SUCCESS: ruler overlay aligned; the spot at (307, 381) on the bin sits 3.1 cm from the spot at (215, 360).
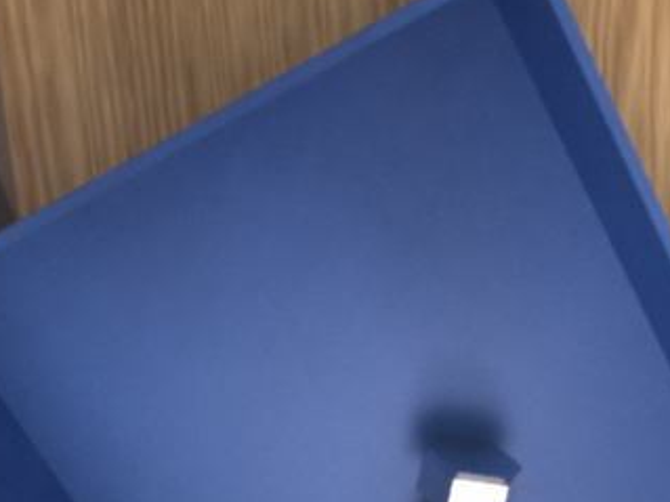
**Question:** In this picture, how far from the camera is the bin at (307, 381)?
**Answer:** around 26.8 cm

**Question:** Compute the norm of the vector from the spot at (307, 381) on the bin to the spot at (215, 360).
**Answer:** 3.1 cm

